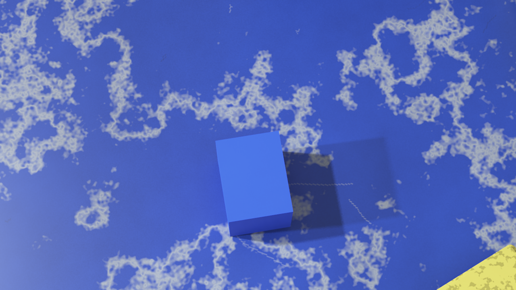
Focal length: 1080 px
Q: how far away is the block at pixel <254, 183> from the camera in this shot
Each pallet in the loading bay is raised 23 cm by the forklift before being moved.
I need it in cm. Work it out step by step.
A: Actual span: about 3.5 cm
Opposite edges: (222, 188), (286, 178)
Apparent span = sqrt((286 - 222)^2 + (188 - 178)^2) = 65 px
Distance from the camera = focal length * actual span / apparent span = 1080 * 3.5 / 65 = 58.2 cm
